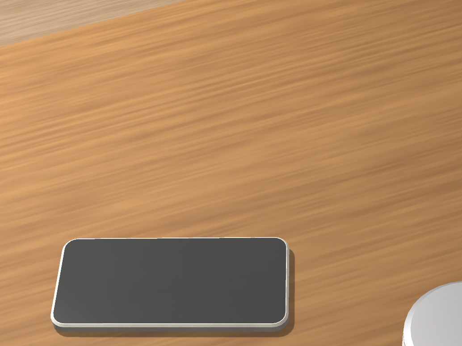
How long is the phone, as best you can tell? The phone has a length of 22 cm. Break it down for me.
Real size = 22.0 cm (given)
No estimate is needed, so the answer is 22.0 cm.
